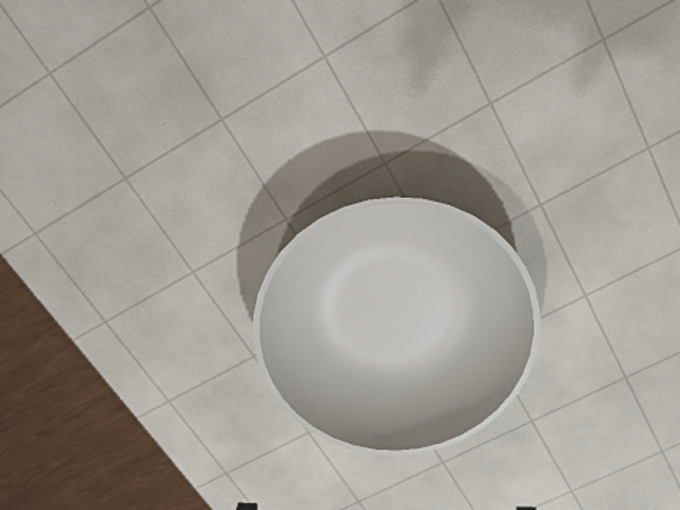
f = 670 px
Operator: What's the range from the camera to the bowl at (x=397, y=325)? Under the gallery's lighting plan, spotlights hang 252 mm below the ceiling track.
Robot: 341 mm
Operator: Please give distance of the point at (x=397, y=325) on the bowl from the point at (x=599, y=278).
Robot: 105 mm
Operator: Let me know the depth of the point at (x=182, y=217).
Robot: 329 mm
